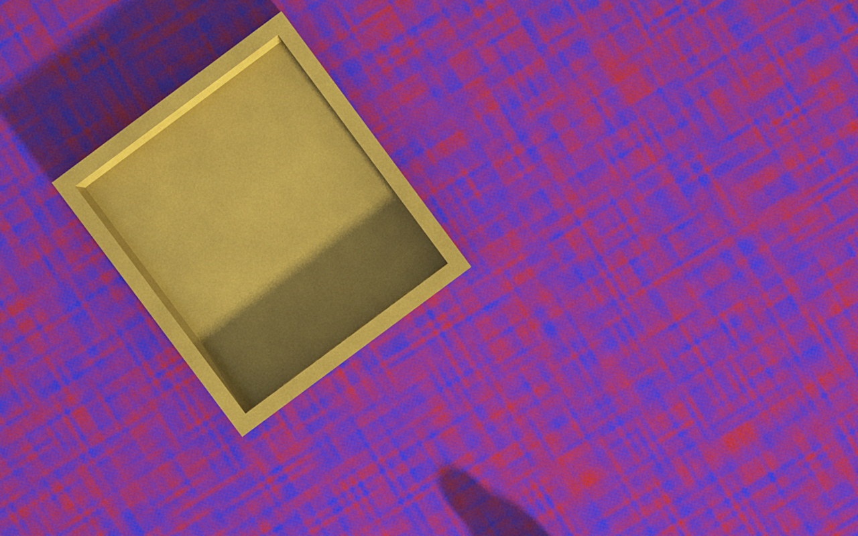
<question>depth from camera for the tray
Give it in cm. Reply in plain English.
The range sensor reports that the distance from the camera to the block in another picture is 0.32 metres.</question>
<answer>Close to 48.3 centimetres.</answer>
